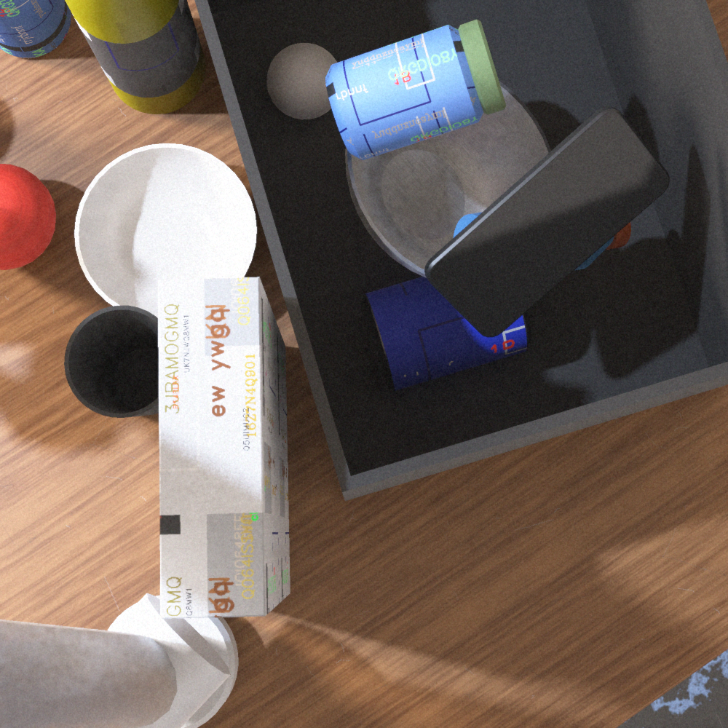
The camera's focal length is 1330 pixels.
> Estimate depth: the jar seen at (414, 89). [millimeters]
About 823mm.
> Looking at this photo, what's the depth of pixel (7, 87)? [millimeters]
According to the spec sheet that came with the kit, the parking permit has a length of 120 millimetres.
About 1031mm.
